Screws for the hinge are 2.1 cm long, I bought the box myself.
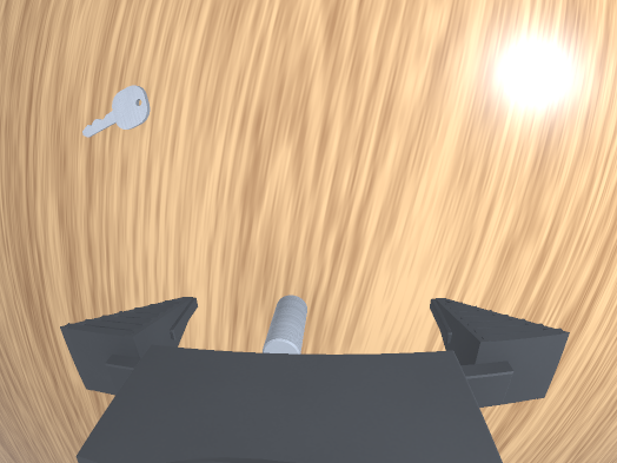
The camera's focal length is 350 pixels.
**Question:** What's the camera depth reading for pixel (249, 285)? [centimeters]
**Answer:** About 19.9 cm

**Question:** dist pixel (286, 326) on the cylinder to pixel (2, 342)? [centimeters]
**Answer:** About 31.5 cm

